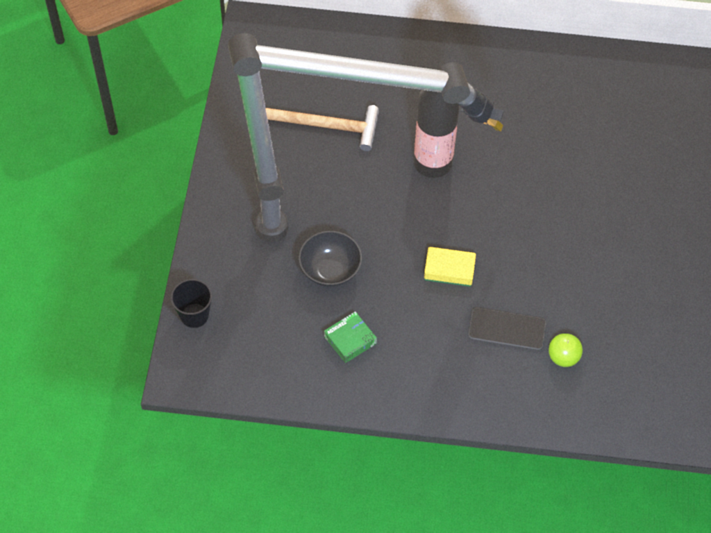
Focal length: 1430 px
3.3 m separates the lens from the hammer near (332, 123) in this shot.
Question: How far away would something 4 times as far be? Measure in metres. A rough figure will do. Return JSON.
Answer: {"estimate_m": 13.2}

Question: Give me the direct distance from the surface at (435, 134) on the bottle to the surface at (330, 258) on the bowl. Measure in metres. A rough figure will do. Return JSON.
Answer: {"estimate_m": 0.4}

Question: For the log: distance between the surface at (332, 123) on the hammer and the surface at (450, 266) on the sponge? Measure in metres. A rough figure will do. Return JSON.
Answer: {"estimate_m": 0.5}

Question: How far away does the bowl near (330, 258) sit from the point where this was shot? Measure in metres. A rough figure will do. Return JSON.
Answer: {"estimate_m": 3.1}

